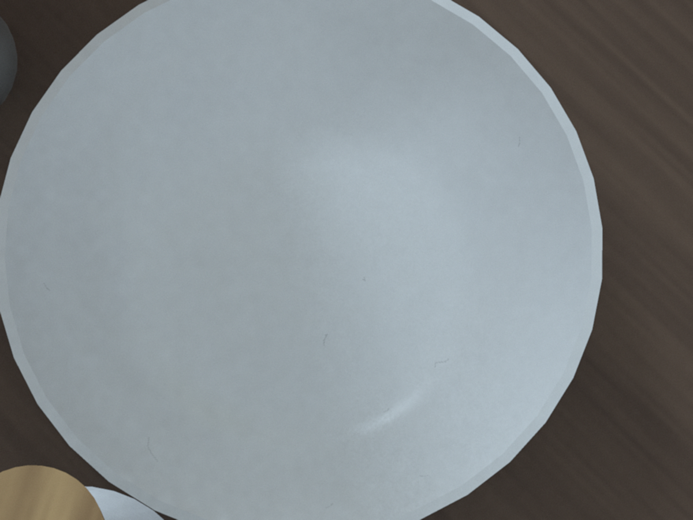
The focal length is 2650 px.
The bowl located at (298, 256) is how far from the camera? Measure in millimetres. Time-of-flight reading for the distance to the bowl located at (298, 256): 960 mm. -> You said it's 960 mm.
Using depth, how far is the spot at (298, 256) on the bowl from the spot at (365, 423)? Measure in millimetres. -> 67 mm
